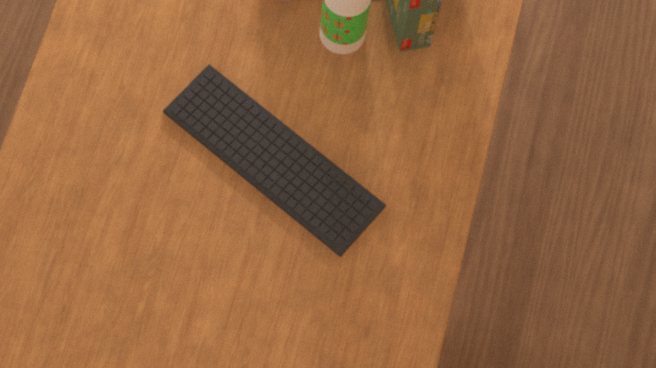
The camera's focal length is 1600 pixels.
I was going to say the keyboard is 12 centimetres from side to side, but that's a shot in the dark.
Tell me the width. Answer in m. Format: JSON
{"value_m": 0.13}
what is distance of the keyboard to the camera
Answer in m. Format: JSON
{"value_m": 2.96}
